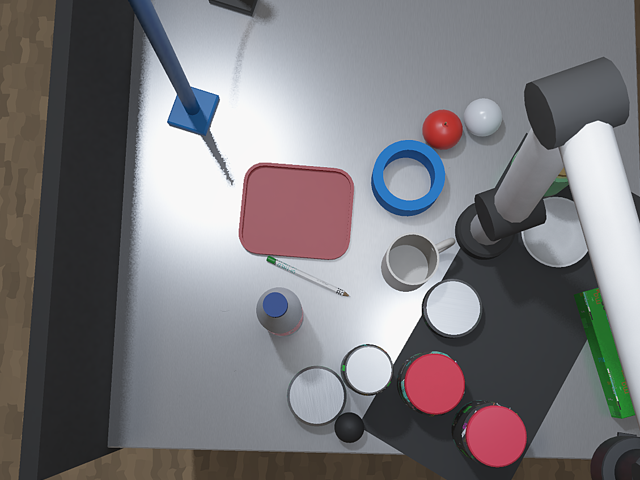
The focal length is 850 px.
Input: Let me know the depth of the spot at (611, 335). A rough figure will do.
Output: Somewhere near 120 cm.
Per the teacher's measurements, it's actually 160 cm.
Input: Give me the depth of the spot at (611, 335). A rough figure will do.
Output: That's 160 cm.
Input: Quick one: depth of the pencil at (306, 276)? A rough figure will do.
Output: It's 167 cm away.
